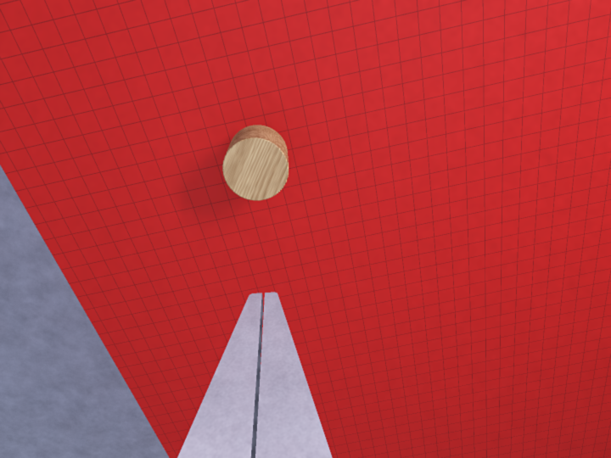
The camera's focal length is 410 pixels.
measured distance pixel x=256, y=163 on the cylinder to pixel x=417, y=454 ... 0.484 m.
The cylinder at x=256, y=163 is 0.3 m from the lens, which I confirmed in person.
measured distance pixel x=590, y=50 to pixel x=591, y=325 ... 0.29 m.
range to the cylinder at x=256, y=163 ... 0.3 m.
